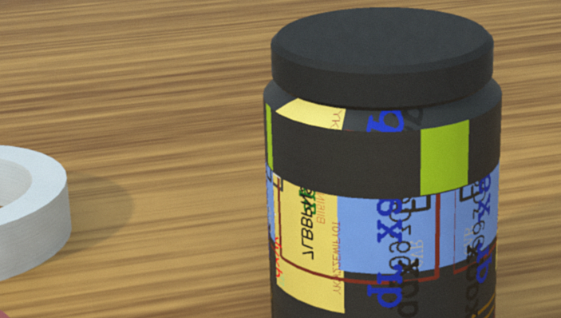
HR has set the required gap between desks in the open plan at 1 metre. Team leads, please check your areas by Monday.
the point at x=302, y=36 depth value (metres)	0.44
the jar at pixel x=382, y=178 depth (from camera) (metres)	0.41
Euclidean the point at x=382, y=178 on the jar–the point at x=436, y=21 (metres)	0.07
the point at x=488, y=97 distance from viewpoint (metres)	0.43
